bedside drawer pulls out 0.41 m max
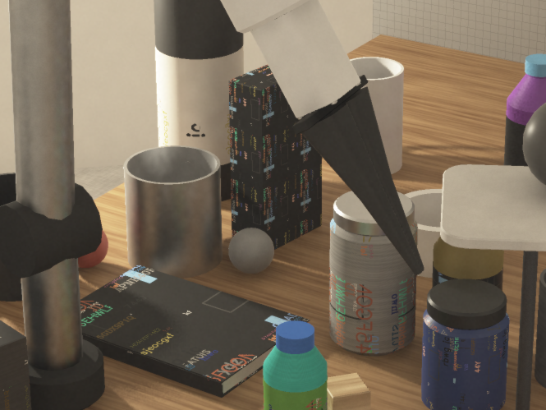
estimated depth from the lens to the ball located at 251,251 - 1.75 m
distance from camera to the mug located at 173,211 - 1.74 m
